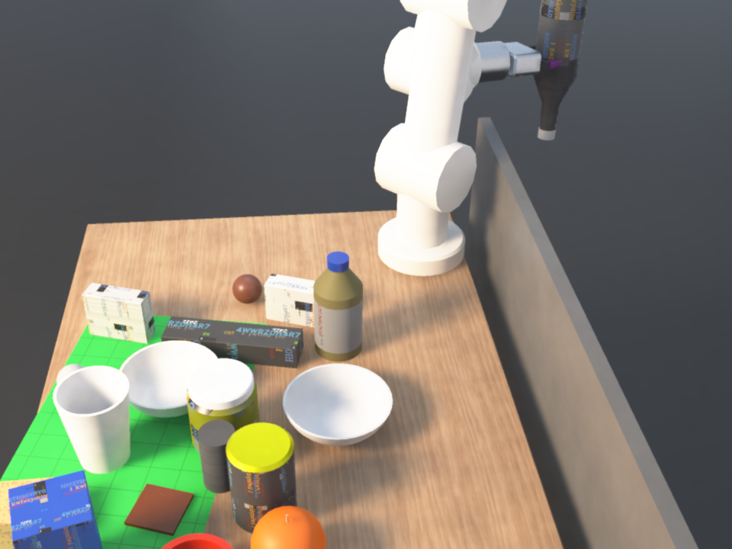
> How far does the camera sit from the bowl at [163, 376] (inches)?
approx. 48.7 inches
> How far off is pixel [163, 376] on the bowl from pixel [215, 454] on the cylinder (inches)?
approx. 9 inches
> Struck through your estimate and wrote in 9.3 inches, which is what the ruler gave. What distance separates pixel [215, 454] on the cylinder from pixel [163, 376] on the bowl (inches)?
9.3 inches
